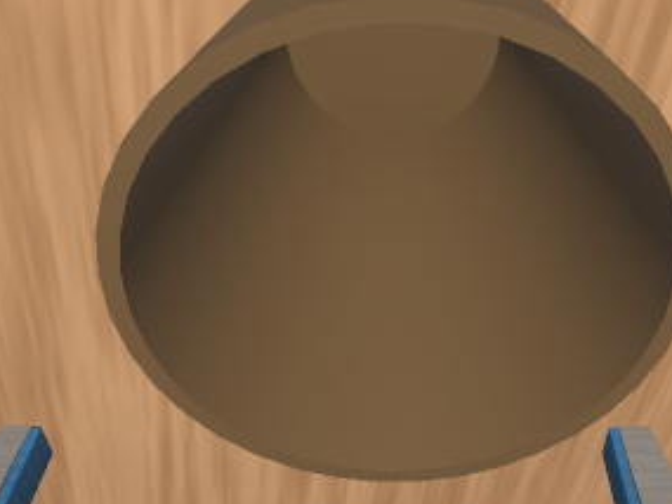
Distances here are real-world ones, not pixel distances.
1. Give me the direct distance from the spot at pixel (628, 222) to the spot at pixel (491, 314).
37 mm
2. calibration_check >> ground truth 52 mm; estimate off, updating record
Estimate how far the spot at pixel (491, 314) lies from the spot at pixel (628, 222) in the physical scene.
52 mm
